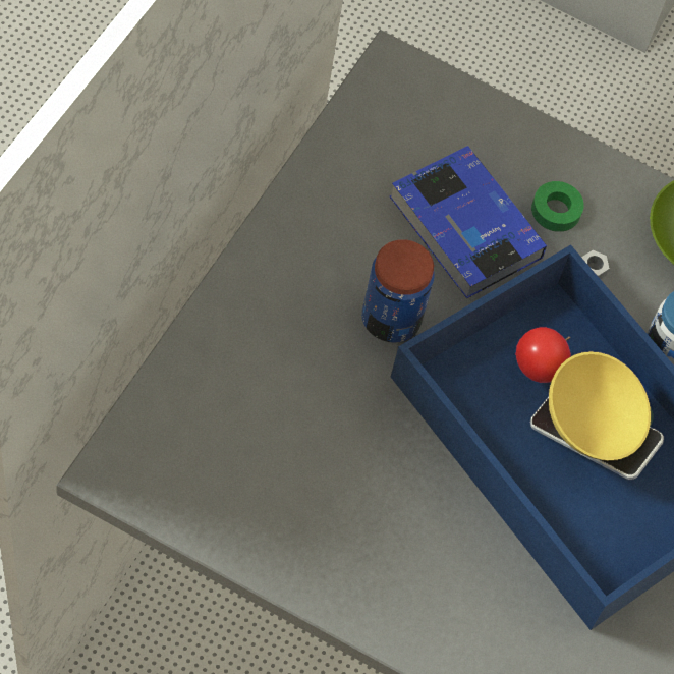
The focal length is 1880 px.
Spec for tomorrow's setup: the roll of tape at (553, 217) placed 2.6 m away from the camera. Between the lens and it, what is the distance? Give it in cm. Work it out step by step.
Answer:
Real size ≈ 6.3 cm
Endpoints: (533, 198), (581, 214)
Size in the image = √((581 - 533)² + (214 - 198)²) = 51 px
Depth = focal length · real size / size in the image = 1880 · 6.3 / 51 = 232.2 cm
